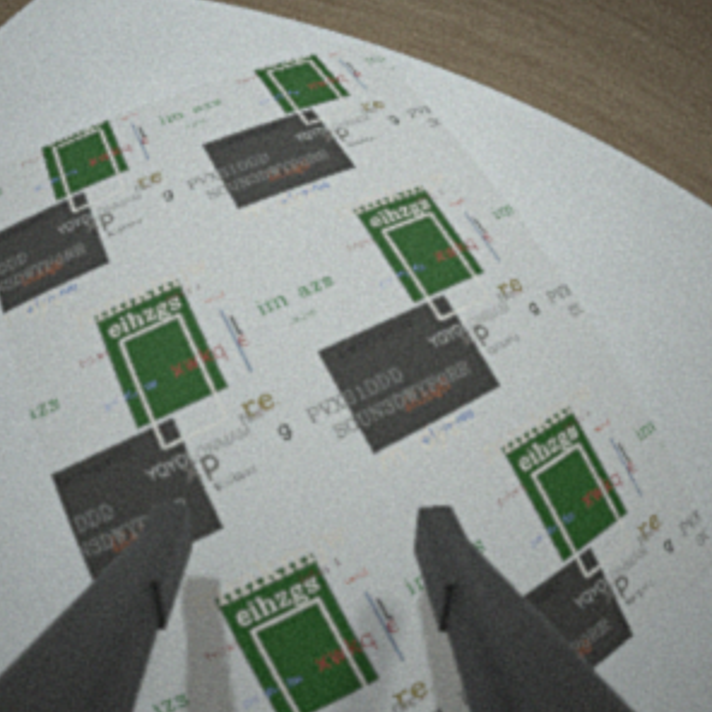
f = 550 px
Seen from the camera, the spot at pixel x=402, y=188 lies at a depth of 8.8 inches.
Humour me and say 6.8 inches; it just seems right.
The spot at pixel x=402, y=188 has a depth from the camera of 8.8 inches.
